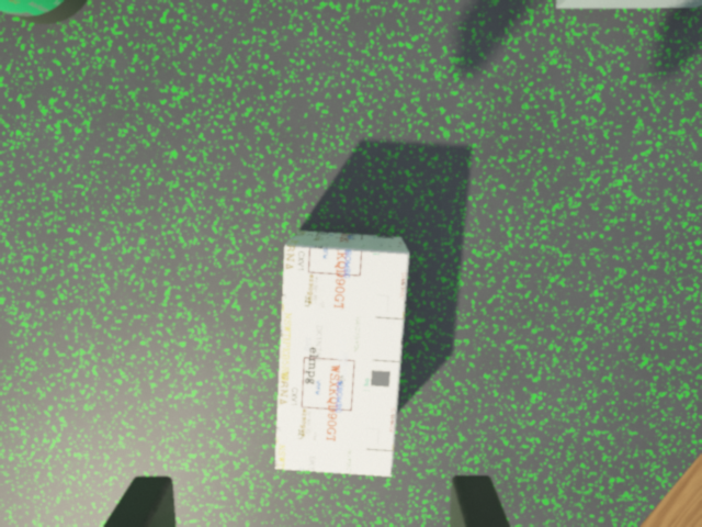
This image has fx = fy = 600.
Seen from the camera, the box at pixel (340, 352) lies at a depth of 235 millimetres.
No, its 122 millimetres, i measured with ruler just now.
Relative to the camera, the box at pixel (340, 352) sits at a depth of 122 millimetres.
